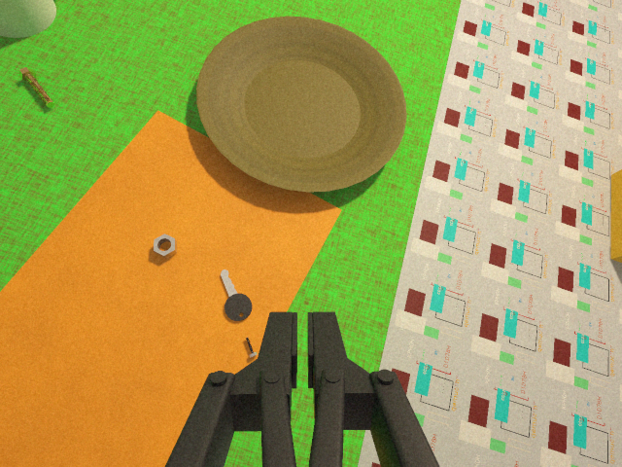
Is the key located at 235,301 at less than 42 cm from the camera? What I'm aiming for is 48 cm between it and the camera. Yes
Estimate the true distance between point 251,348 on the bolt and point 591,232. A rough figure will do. 128 cm
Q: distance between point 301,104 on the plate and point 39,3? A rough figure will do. 30 cm
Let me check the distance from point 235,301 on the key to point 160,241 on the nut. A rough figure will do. 9 cm
